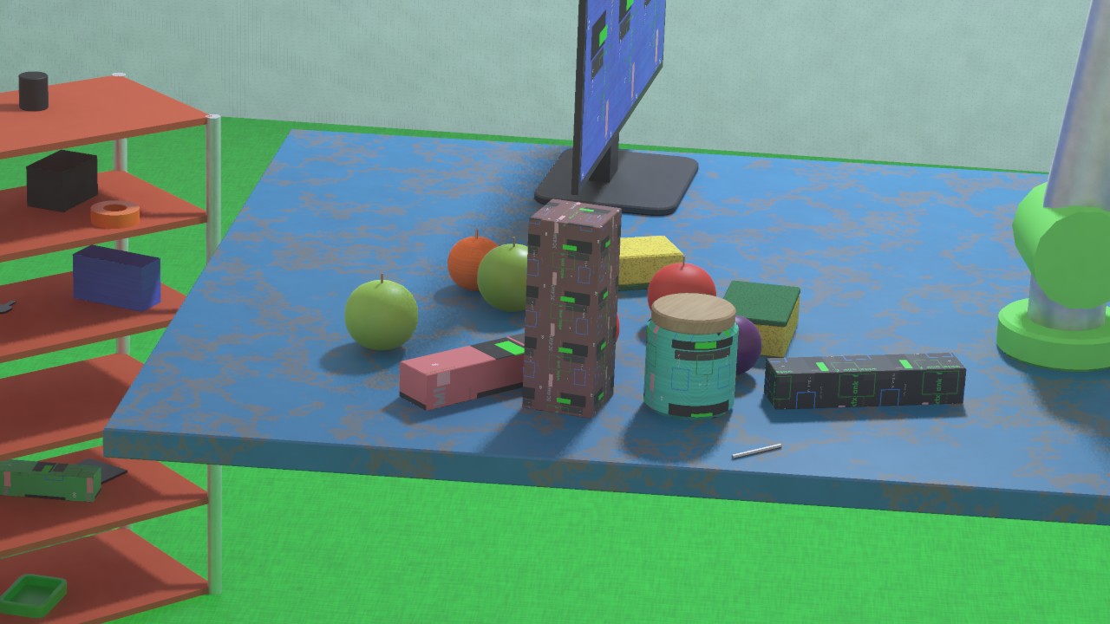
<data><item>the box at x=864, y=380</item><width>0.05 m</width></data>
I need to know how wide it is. 0.05 m, going by the figure you gave.
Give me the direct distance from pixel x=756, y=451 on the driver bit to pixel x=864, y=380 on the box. Straight line: 0.17 m.
